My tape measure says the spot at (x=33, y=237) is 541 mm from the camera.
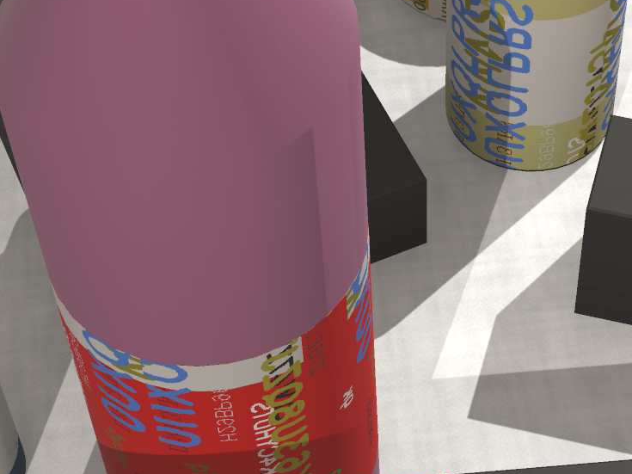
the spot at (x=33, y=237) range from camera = 541 mm
